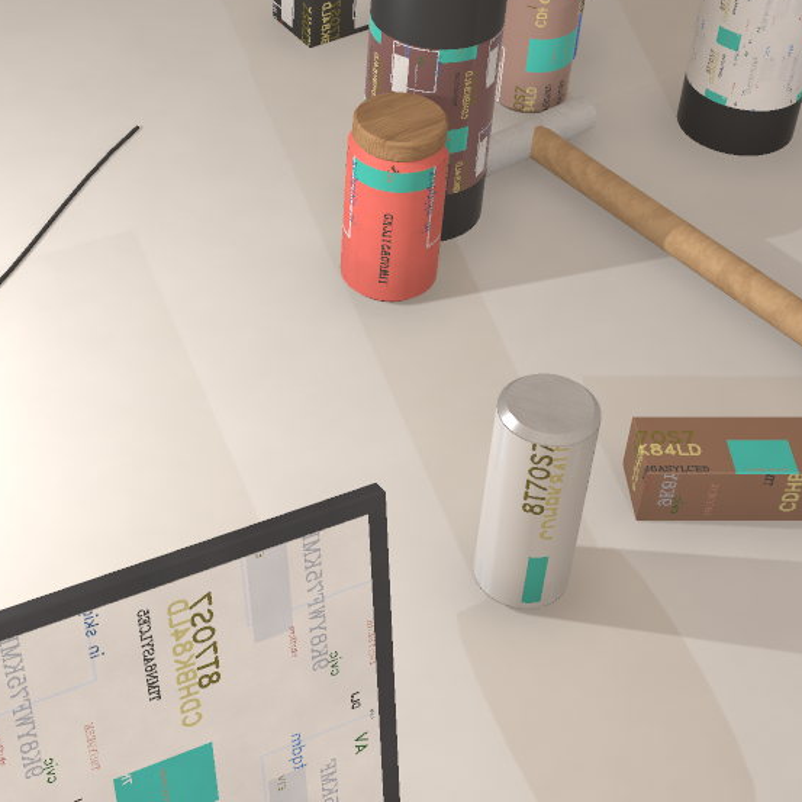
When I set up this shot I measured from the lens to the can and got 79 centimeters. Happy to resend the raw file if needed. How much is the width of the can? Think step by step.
Depth ≈ 79.0 cm (given)
Opposite edges: (485, 481), (584, 501)
Size in pixels = √((584 − 485)² + (501 − 481)²) = 101 px
Focal length ≈ 1720 px
Real size = depth × size in pixels ÷ focal length = 79.0 × 101 ÷ 1720 = 4.6 cm
